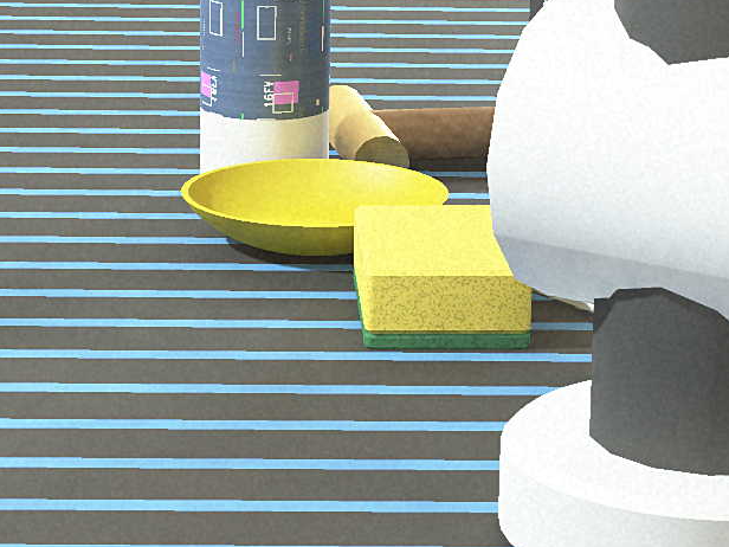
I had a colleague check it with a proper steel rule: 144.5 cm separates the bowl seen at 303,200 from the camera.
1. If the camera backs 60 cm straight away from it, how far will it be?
204.5 cm.
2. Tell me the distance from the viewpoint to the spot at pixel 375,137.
148.6 cm.
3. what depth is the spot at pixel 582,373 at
121.5 cm.
